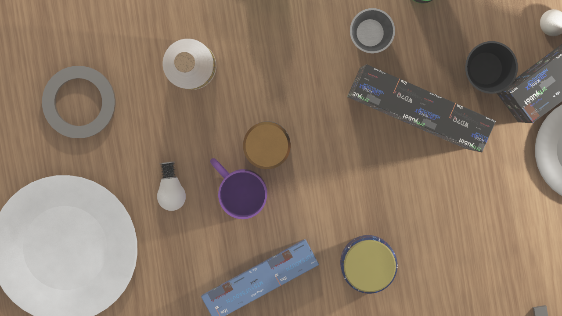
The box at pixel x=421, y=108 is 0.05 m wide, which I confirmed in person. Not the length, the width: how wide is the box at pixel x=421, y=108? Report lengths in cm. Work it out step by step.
True size ≈ 5.0 cm (your figure)
So the width is 5.0 cm.
